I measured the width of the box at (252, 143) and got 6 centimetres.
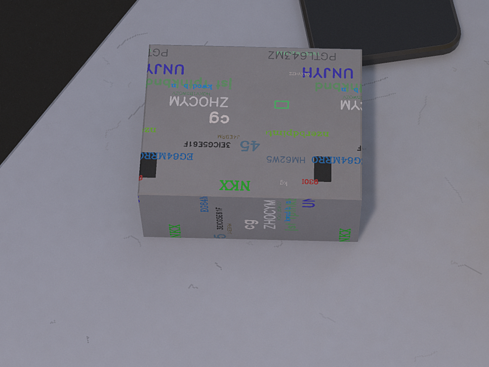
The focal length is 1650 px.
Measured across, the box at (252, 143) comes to 6 centimetres.
